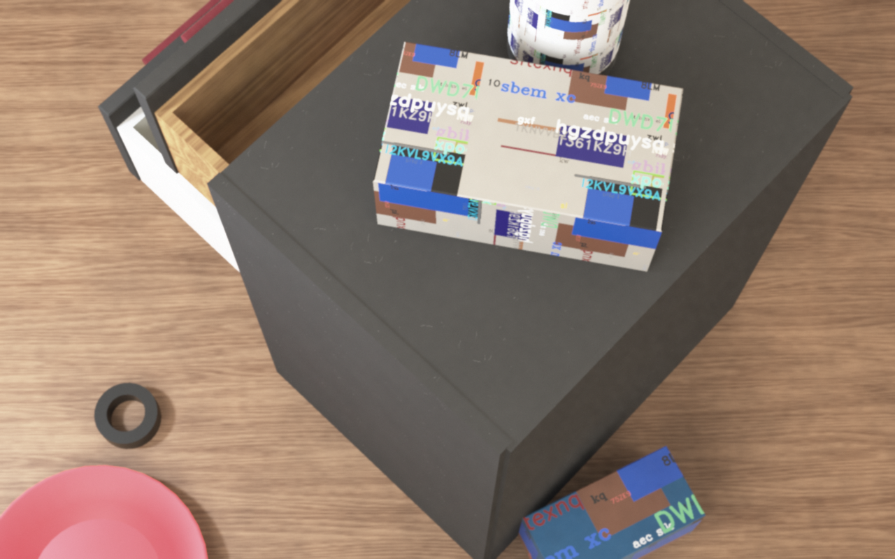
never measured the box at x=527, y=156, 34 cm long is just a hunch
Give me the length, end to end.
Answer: Roughly 16 cm.
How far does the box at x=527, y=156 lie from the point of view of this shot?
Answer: Maybe 82 cm.
